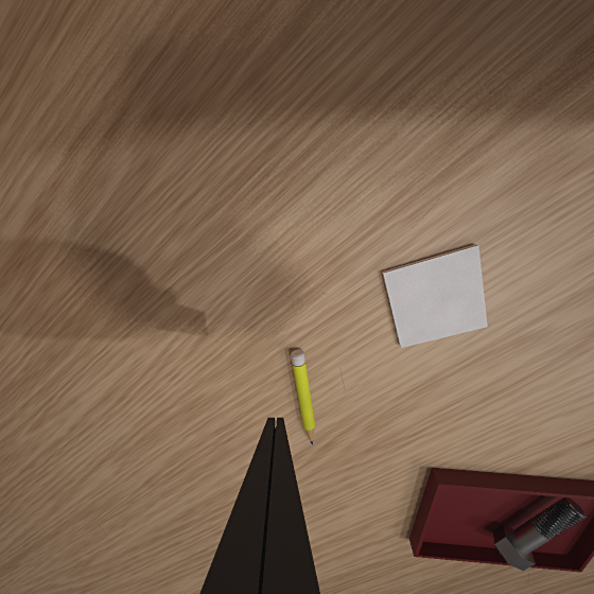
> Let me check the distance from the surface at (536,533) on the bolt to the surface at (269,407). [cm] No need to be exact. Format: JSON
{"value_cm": 24}
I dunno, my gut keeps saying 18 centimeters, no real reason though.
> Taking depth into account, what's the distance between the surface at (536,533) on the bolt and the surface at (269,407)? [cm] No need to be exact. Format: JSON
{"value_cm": 24}
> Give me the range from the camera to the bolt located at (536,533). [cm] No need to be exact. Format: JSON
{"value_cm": 23}
